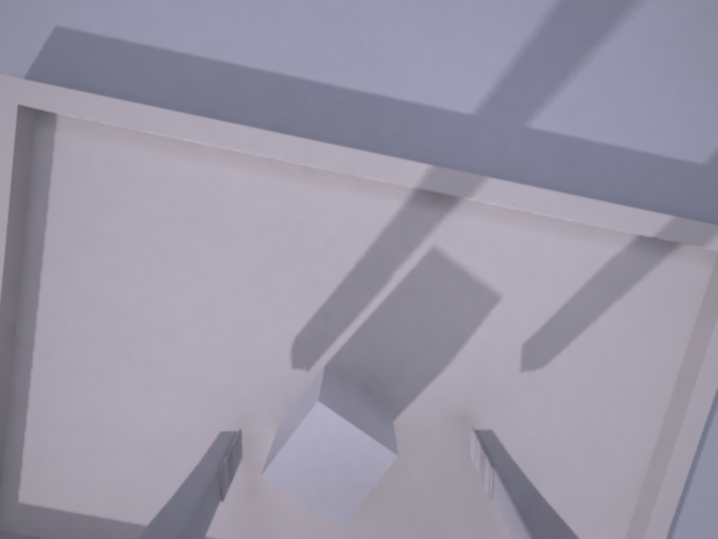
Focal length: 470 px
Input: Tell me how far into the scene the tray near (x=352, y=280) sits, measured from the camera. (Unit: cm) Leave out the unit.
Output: 16
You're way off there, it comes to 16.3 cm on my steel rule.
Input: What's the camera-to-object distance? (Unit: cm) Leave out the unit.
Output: 16.3
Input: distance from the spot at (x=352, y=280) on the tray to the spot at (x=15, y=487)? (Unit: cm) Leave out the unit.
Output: 14.8
